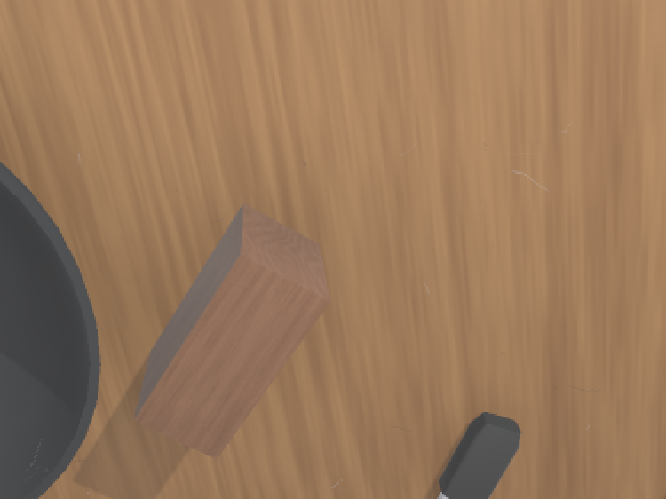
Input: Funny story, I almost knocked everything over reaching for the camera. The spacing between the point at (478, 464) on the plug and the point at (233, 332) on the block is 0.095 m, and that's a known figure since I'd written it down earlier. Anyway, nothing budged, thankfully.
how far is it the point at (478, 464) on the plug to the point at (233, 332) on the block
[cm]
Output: 9.5
